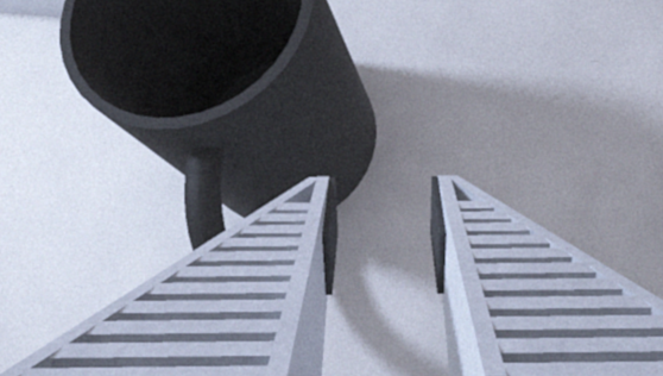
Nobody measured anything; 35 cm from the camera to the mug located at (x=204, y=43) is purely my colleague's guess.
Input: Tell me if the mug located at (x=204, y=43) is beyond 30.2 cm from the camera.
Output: no
